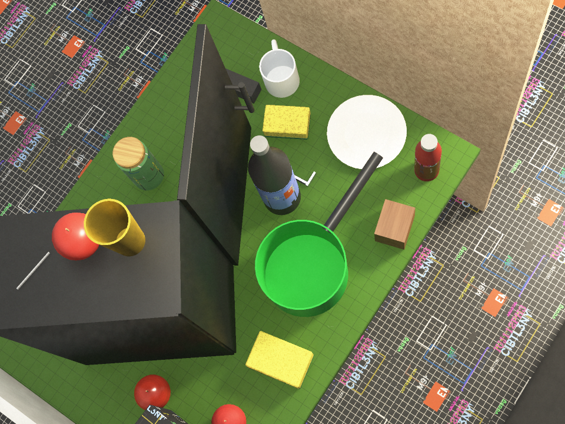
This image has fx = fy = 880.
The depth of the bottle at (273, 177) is 1.56 metres.
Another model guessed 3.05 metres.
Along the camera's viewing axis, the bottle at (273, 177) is 1.56 metres out.
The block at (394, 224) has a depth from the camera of 1.66 metres.
